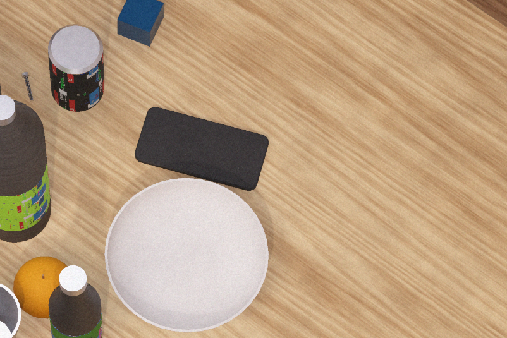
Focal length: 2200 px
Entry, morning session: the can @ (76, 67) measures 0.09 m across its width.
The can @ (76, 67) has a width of 0.09 m.
